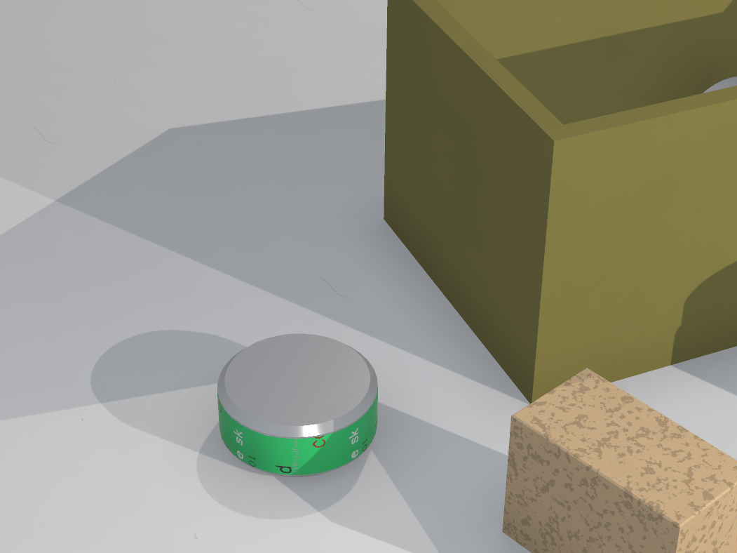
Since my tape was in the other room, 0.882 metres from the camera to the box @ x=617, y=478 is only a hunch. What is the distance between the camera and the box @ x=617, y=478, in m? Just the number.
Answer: 0.761
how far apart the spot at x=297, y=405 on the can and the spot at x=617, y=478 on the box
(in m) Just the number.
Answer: 0.186
